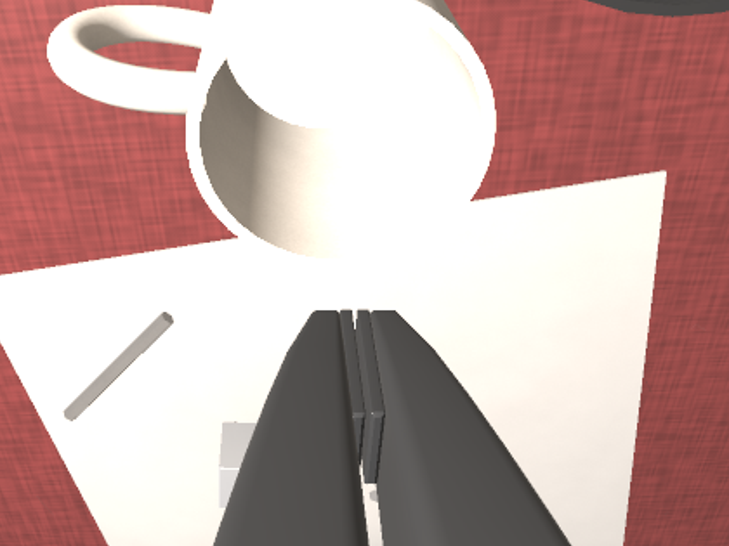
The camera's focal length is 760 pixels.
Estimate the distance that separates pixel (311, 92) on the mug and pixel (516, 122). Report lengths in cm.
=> 7
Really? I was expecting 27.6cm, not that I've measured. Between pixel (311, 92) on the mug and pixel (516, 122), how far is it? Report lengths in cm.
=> 7
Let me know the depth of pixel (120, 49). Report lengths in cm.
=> 23
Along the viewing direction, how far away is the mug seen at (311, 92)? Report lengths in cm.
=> 24
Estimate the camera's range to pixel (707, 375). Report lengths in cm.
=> 33.6
